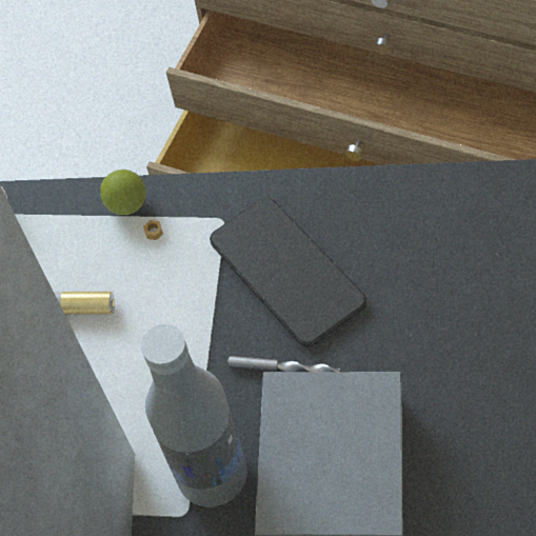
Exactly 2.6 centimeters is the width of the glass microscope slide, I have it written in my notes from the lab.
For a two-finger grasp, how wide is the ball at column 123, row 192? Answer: 4 centimeters
